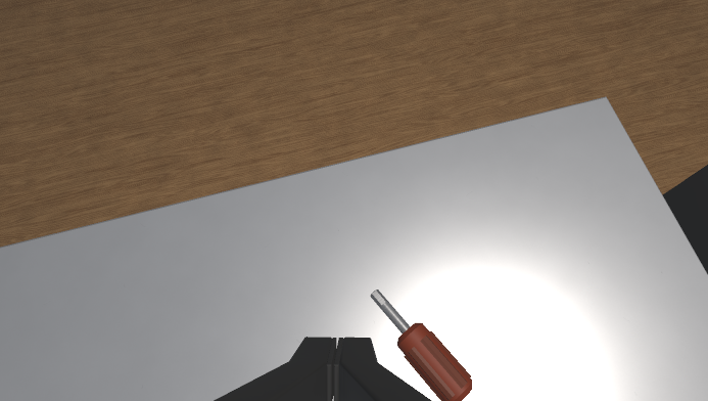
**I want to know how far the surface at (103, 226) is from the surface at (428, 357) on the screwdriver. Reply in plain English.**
In the real scene, the surface at (428, 357) on the screwdriver and the surface at (103, 226) are separated by 24.7 centimetres, point to point.

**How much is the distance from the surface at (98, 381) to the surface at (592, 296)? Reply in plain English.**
In the real scene, the surface at (98, 381) and the surface at (592, 296) are separated by 32.2 centimetres, point to point.

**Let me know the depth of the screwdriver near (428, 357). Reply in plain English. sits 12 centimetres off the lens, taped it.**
The screwdriver near (428, 357) sits 12 centimetres from the camera.

